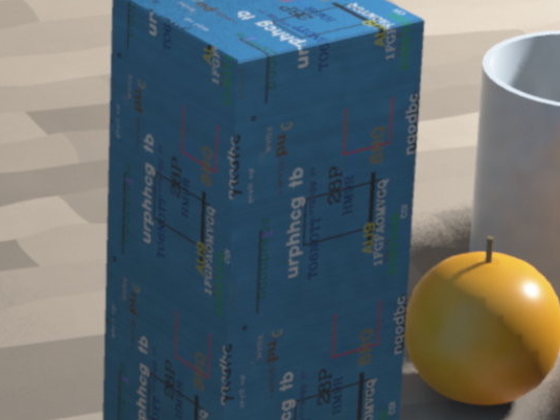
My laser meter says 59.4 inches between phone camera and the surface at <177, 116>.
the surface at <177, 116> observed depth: 59.4 inches
